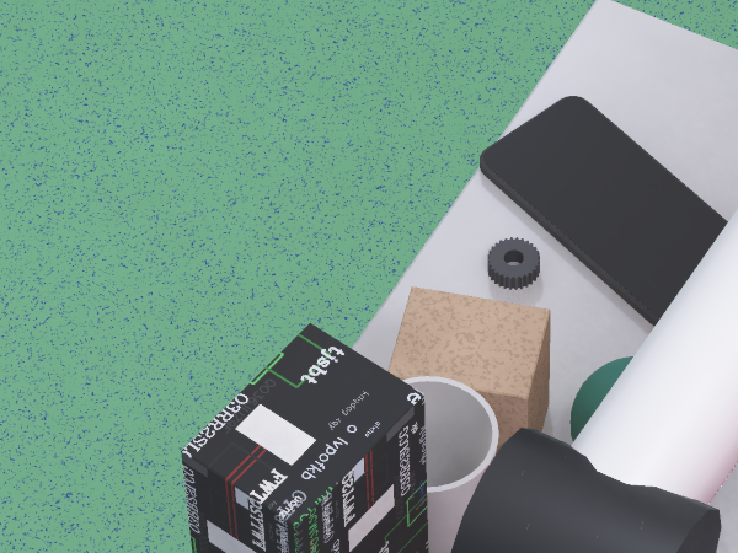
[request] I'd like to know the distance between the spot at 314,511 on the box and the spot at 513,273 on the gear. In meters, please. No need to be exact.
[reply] roughly 0.3m
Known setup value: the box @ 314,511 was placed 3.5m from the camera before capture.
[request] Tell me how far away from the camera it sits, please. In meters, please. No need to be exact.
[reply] 3.5m
